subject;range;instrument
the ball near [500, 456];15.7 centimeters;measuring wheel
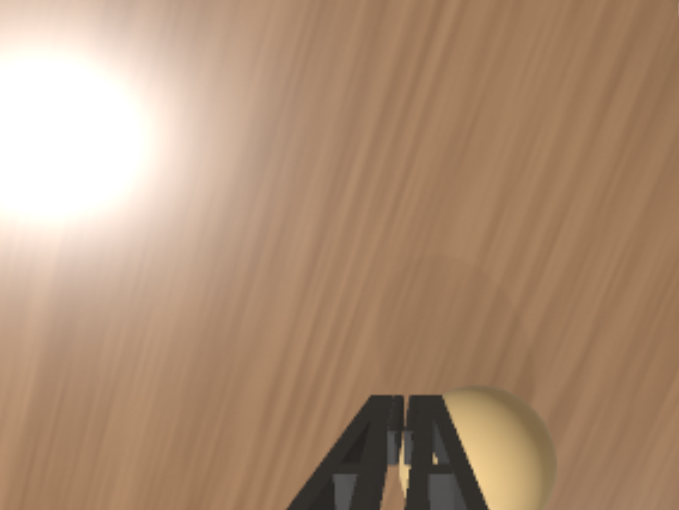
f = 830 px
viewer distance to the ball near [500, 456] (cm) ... 15.7
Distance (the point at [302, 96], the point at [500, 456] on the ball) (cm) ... 8.5
